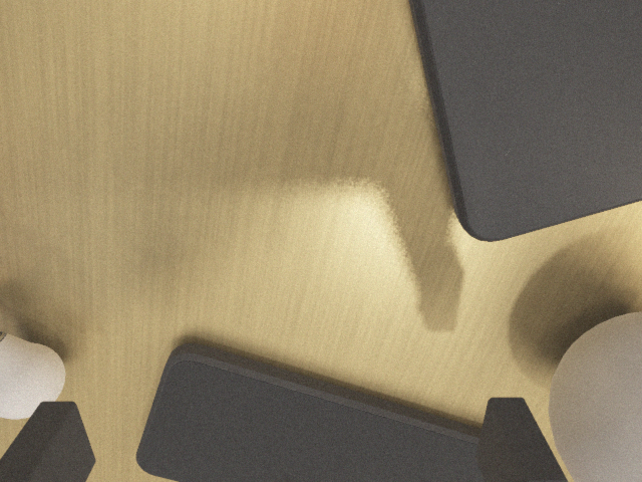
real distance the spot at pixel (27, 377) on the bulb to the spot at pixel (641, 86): 19.3cm
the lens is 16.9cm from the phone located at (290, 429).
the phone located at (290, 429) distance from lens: 16.9cm
